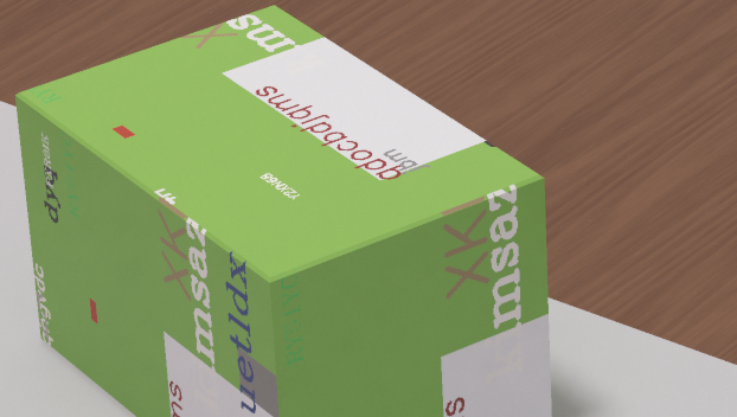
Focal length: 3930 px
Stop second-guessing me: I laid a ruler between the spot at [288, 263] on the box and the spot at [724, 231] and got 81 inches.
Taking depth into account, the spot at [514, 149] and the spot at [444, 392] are 84 inches apart.
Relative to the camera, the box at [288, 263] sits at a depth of 34 inches.
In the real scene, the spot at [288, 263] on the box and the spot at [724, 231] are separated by 81 inches, point to point.
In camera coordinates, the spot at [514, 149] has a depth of 120 inches.
